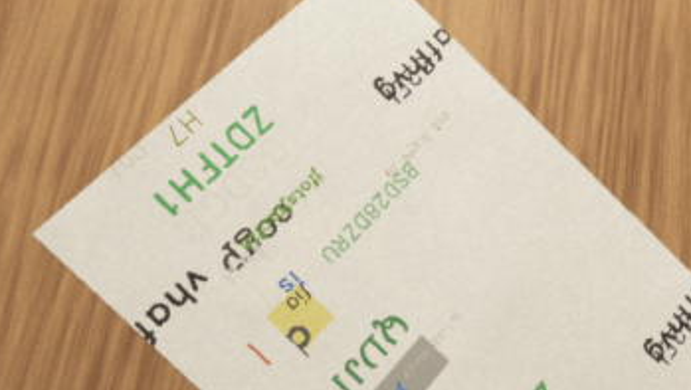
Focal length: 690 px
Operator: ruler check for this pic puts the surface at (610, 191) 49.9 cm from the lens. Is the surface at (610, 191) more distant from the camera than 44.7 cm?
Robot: yes
